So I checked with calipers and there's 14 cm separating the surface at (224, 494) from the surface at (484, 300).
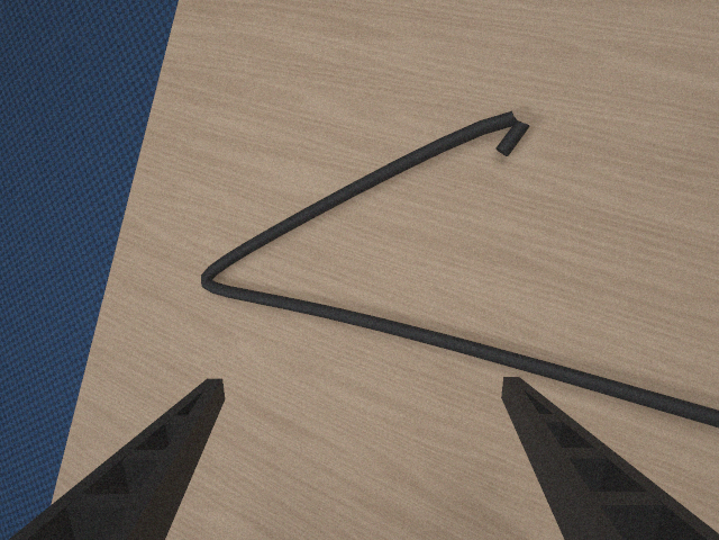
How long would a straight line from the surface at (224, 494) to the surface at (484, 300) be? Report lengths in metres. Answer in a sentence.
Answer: It comes to 0.14 m.
